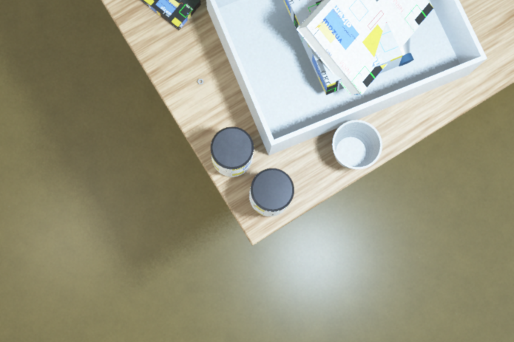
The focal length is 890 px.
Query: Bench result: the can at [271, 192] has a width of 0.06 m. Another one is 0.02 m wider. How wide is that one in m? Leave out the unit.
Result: 0.08
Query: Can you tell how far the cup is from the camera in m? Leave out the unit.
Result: 1.32
